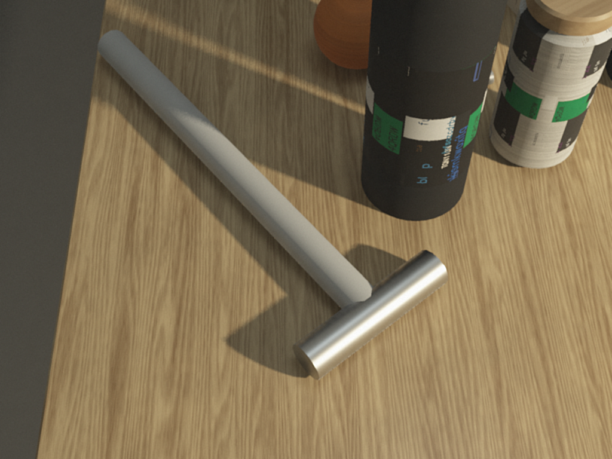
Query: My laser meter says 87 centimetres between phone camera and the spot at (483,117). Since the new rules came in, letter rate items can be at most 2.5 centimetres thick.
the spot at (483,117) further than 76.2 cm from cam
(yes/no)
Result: Yes.
